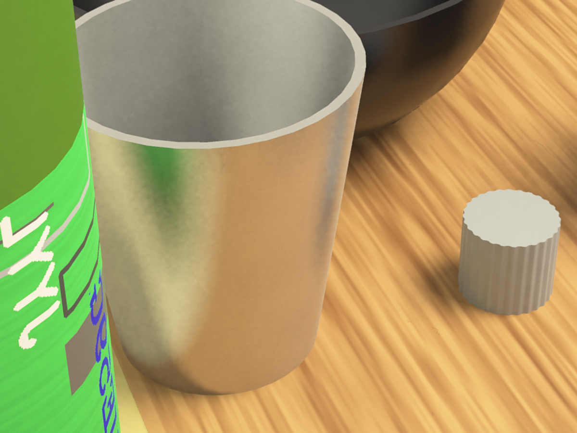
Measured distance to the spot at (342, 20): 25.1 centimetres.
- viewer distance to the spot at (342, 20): 25.1 centimetres
